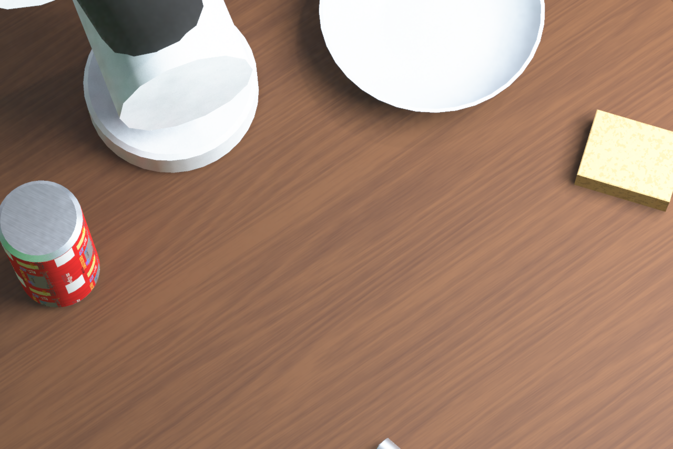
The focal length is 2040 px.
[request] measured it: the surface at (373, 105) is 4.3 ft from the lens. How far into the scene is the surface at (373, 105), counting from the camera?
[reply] 4.3 ft
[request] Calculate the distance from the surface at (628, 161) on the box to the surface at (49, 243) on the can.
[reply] 1.2 ft
